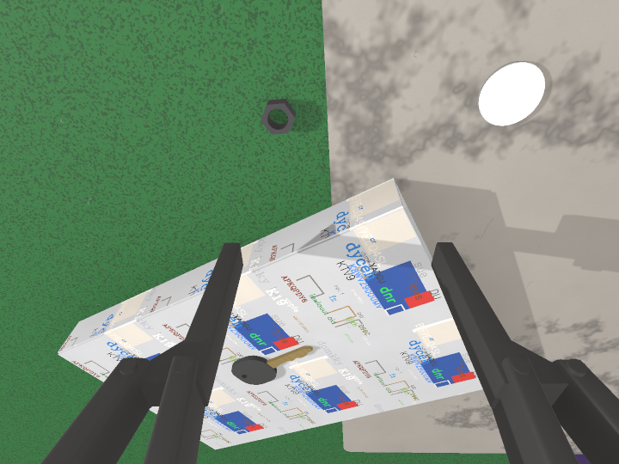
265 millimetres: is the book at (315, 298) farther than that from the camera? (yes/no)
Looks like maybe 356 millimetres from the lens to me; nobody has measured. no
